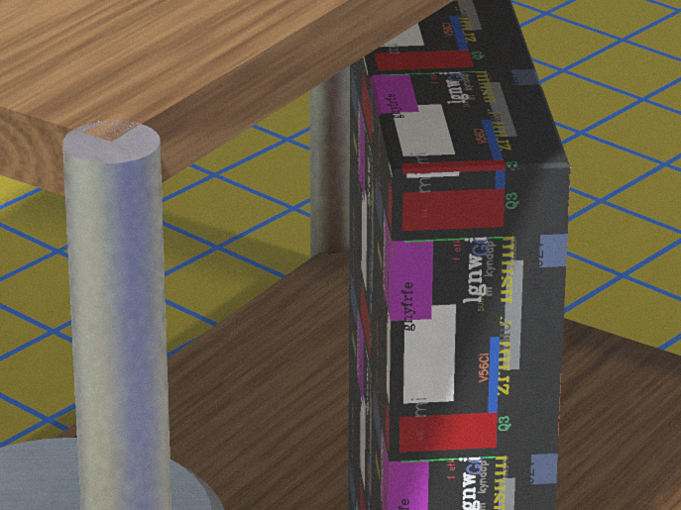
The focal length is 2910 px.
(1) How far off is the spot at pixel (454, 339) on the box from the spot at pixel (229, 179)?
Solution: 15.9 inches
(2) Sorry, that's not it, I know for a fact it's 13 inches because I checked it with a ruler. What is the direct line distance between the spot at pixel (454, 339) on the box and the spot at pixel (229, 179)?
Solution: 13 inches
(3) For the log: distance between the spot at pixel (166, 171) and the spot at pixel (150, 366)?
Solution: 1 inch
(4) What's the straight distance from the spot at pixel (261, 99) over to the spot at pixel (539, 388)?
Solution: 5.5 inches
